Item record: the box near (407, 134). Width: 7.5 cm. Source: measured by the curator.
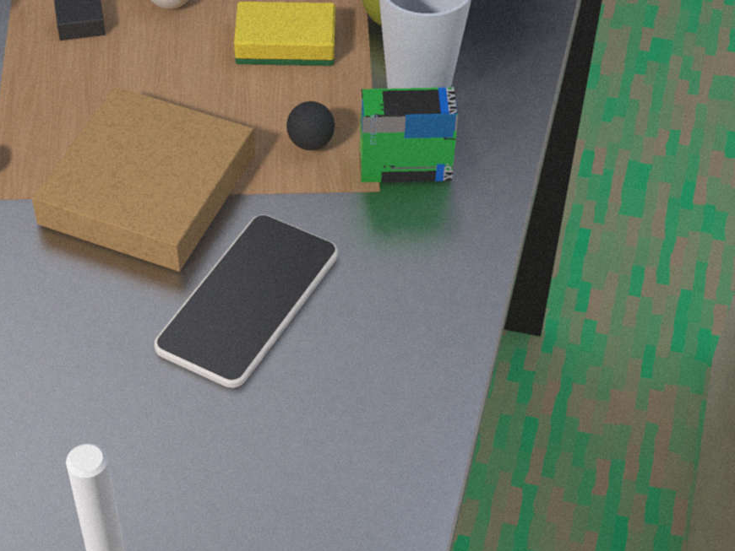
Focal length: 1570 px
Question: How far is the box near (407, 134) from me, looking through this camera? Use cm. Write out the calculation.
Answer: Physical span = 7.5 cm (from the question)
Edge pixels: (360, 135), (456, 133)
Apparent span = sqrt((456 - 360)^2 + (135 - 133)^2) = 96 px
Distance = focal length * physical span / apparent span = 1570 * 7.5 / 96 = 122.7 cm
